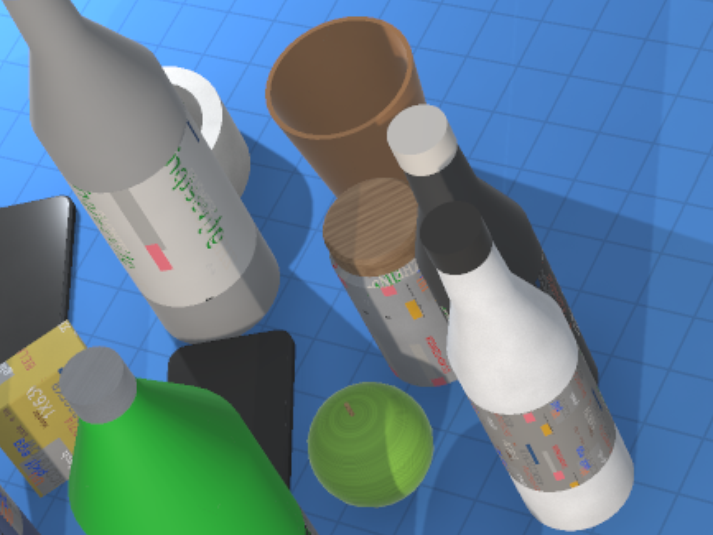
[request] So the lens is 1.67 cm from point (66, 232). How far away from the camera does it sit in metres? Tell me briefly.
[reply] Roughly 1.67 metres. The 1.67 cm figure must have the wrong number or unit.
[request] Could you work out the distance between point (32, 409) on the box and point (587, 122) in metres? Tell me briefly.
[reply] My estimate is 0.36 metres.
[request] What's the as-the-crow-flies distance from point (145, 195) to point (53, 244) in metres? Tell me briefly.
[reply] Roughly 0.2 metres in a straight line.
